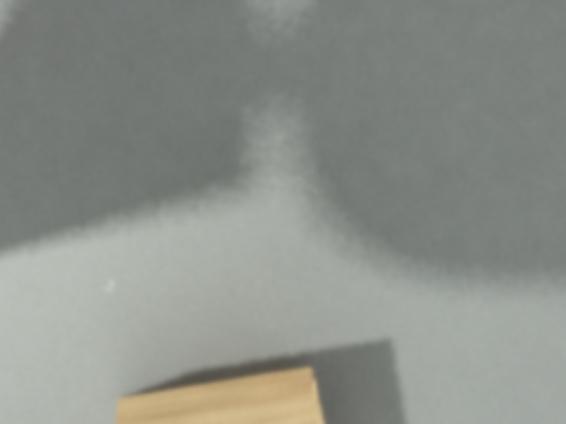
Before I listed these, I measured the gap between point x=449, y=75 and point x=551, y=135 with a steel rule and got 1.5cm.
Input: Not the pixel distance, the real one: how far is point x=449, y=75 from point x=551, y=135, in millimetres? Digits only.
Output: 15
